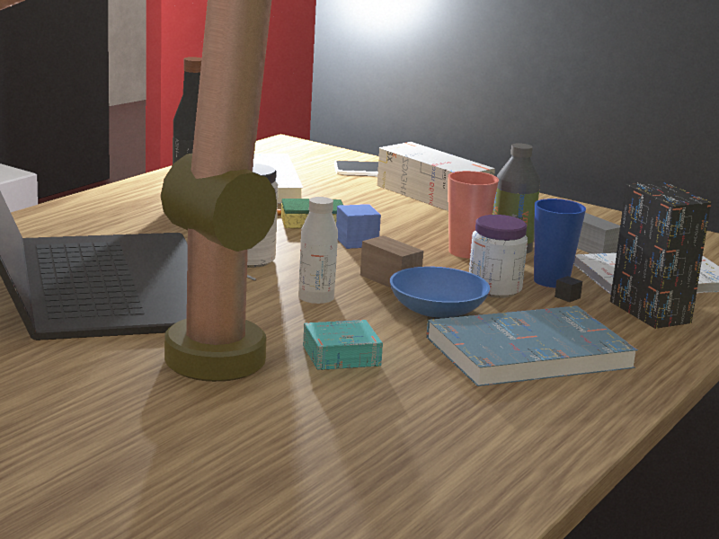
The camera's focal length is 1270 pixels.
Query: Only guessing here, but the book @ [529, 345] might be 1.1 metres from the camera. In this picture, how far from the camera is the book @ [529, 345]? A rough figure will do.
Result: ~1.5 metres
